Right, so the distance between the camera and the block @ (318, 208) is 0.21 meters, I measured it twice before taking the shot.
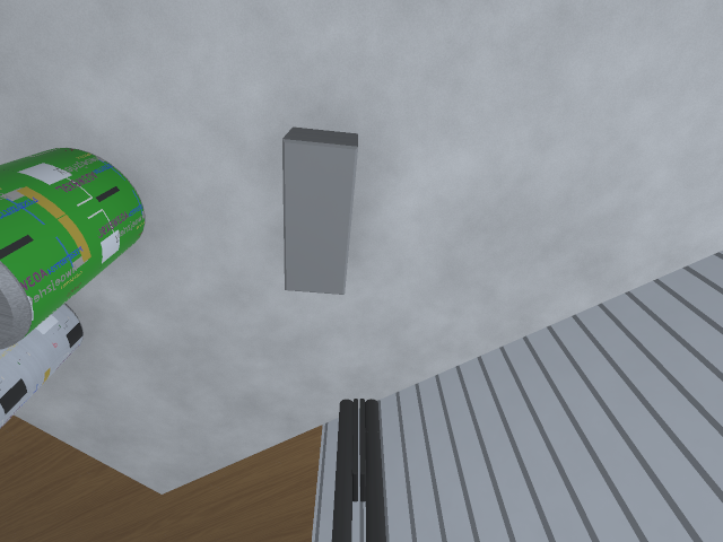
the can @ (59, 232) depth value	0.18 meters.
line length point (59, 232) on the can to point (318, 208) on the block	0.13 meters.
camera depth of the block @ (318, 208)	0.21 meters.
